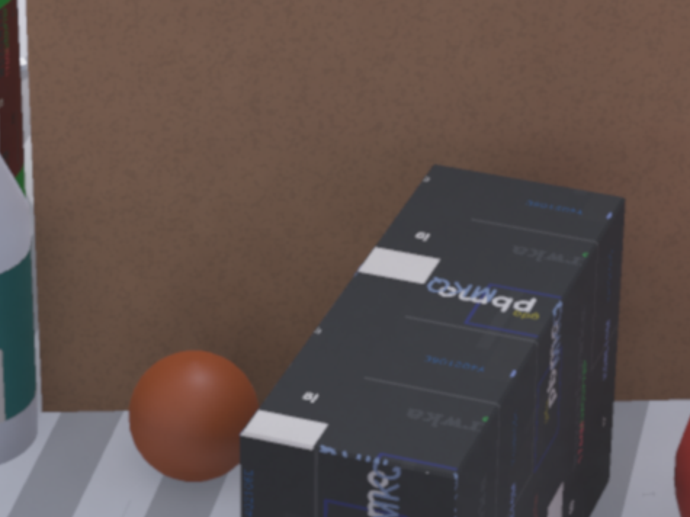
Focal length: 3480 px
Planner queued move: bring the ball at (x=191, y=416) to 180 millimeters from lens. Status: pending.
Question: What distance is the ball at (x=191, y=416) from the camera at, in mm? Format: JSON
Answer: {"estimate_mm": 1033}

